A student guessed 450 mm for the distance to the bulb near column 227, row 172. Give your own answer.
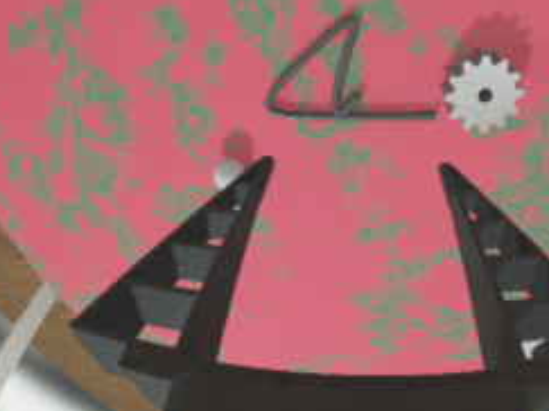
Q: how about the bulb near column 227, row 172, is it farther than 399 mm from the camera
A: no
